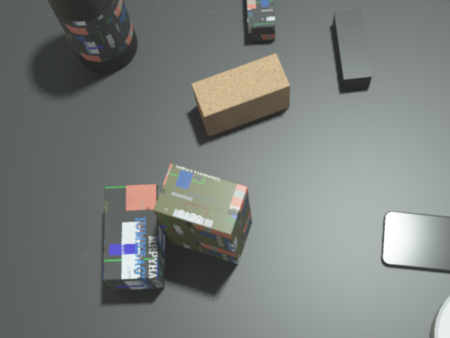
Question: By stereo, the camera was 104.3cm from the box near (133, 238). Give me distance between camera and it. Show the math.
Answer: Distance = 104.3 cm (from the question)
There's nothing to calculate: the depth is 104.3 cm.
